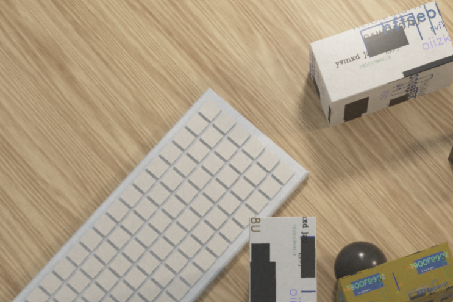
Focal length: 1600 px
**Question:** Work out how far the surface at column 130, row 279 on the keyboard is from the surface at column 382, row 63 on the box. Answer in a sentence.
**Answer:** Going straight from the surface at column 130, row 279 on the keyboard to the surface at column 382, row 63 on the box covers 0.31 m.

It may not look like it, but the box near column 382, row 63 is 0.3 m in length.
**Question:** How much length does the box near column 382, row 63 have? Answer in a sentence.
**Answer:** The true length of the box near column 382, row 63, not its pixel size, is 0.3 m.

